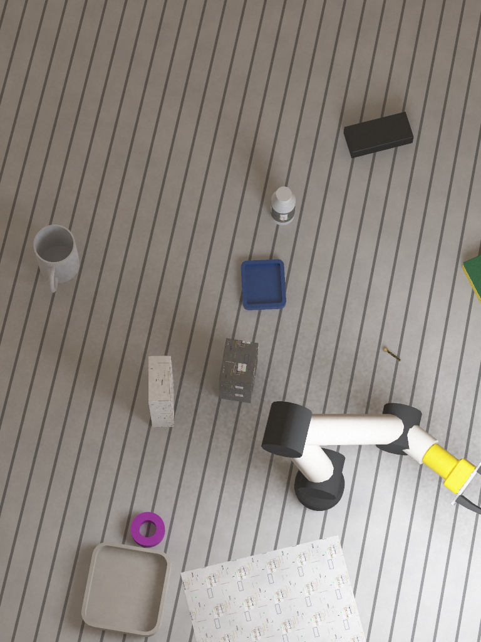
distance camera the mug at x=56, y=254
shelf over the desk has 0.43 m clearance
3.6 m.
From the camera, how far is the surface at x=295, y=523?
3.45 m.
